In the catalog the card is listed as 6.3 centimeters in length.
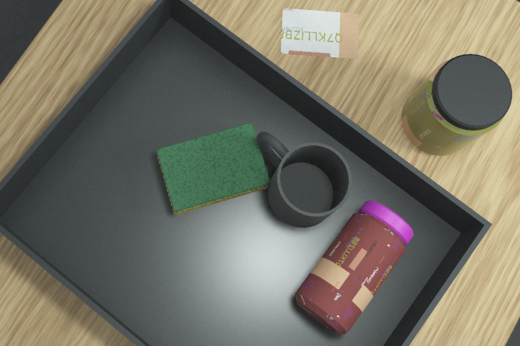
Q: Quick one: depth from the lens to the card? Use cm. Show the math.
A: Physical size = 6.3 cm (as stated)
Edge pixels: (281, 30), (357, 36)
Size in the image = sqrt((357 - 281)^2 + (36 - 30)^2) = 76 px
Focal length: about 850 px
Depth = focal length * physical size / size in the image = 850 * 6.3 / 76 = 70.5 cm
